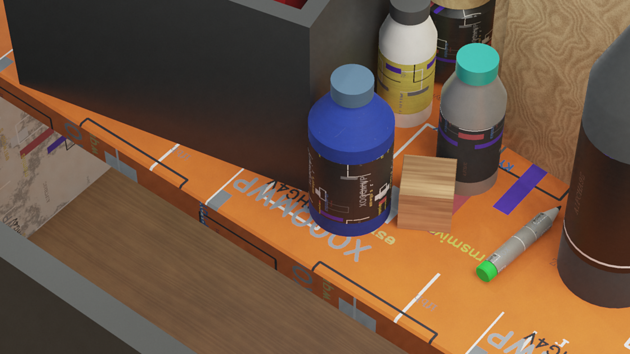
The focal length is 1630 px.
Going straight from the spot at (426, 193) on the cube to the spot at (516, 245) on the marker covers 75 millimeters.
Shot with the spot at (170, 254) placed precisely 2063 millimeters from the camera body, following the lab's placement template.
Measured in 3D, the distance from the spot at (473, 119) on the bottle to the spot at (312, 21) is 130 millimeters.
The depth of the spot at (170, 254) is 2063 millimeters.
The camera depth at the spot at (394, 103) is 1136 millimeters.
